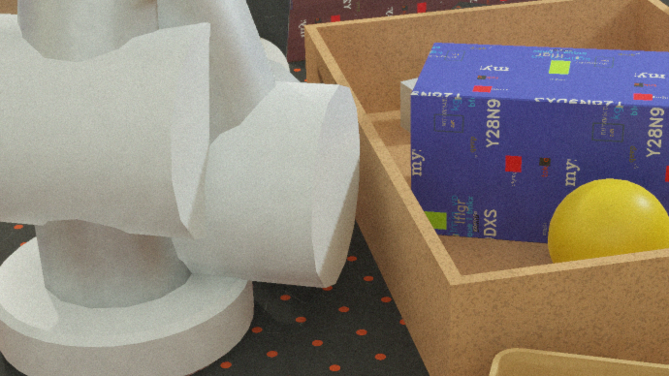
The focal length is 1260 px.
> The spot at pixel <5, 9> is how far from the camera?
319 centimetres
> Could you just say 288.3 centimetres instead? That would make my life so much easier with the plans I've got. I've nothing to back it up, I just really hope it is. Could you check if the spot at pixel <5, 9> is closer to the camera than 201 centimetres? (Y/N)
N
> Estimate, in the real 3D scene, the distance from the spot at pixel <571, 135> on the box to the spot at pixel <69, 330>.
30.5 centimetres
